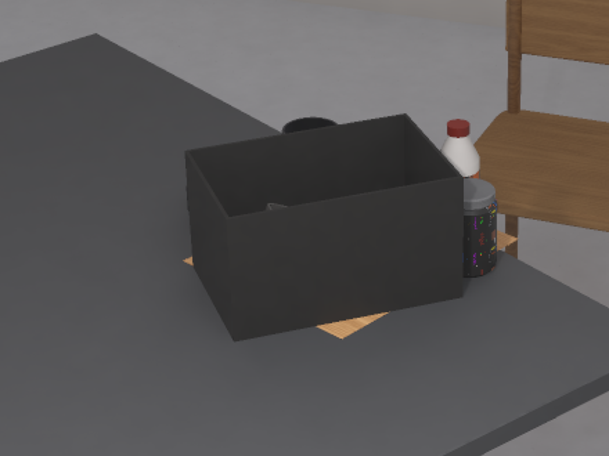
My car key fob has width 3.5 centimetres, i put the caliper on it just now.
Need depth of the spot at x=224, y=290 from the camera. 224 centimetres.
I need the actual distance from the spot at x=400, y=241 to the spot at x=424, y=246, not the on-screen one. 3 centimetres.
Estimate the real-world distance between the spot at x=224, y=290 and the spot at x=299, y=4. 357 centimetres.
